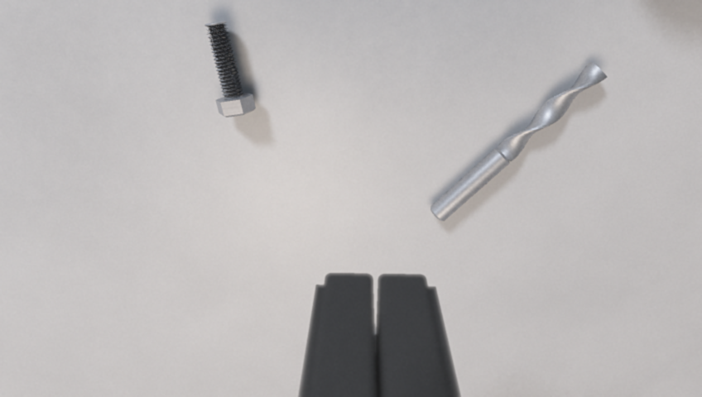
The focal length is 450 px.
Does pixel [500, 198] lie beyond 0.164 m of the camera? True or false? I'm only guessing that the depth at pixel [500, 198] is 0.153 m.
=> True
